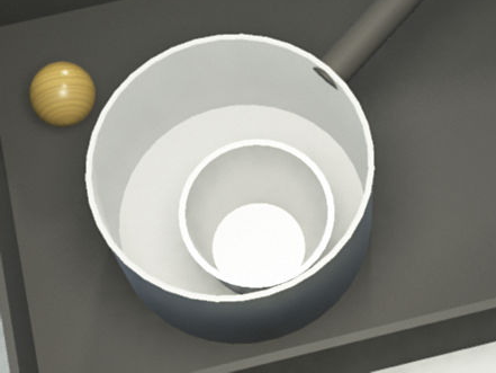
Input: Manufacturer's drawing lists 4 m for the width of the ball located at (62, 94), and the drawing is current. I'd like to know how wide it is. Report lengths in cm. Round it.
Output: 4 m can't be right. It looks like about 4 centimeters.
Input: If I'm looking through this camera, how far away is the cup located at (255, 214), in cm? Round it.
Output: 100 centimeters.
